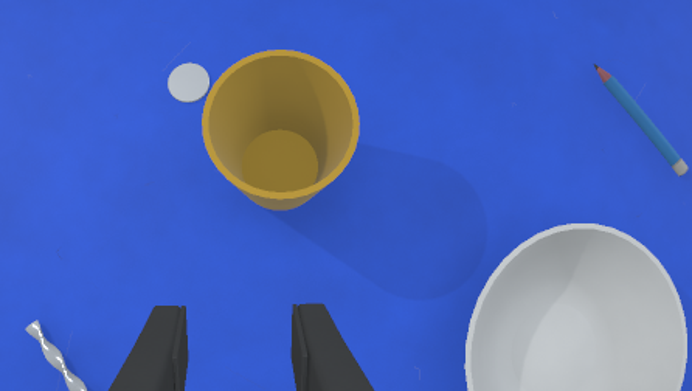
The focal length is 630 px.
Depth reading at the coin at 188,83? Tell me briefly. 36.1 centimeters from the camera.
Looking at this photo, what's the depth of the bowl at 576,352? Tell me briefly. Somewhere near 35.1 centimeters.
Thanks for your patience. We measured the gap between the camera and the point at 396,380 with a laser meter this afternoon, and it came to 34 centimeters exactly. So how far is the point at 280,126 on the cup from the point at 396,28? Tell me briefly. 10 centimeters
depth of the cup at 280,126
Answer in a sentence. The camera is 35.4 centimeters from the cup at 280,126.
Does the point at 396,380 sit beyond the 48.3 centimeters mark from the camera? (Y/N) N
